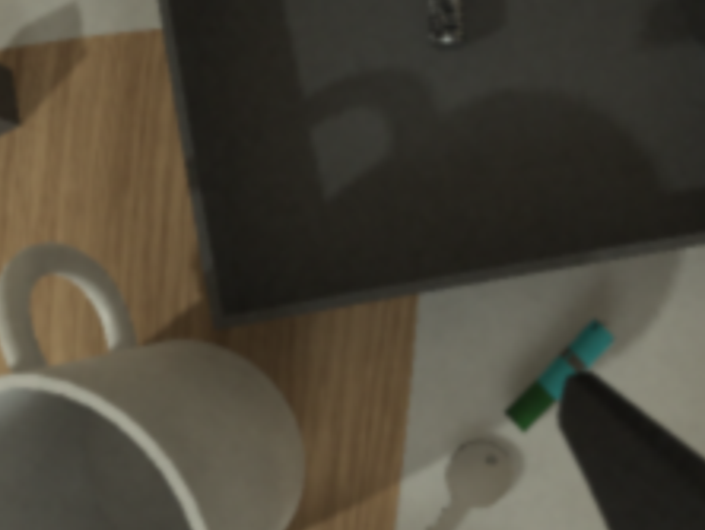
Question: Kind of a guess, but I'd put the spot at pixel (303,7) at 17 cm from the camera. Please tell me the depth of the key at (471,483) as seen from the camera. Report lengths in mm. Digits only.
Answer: 212

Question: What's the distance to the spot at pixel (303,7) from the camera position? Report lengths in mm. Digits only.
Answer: 224

